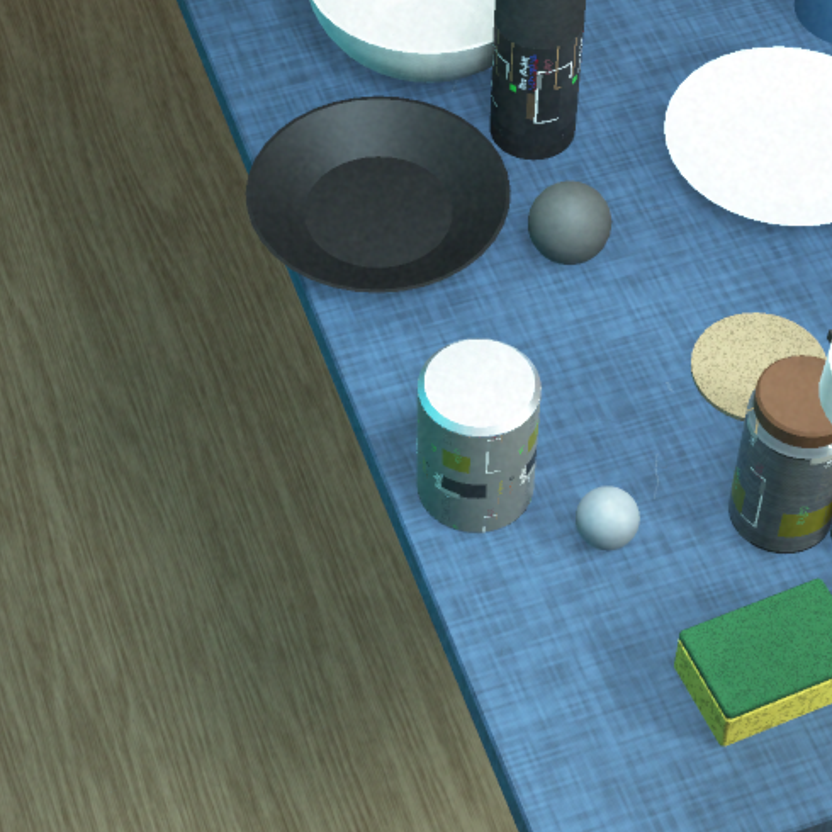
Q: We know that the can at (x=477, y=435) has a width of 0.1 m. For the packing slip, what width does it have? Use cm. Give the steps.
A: True span ≈ 10.0 cm (your figure)
So the width is 10.0 cm.
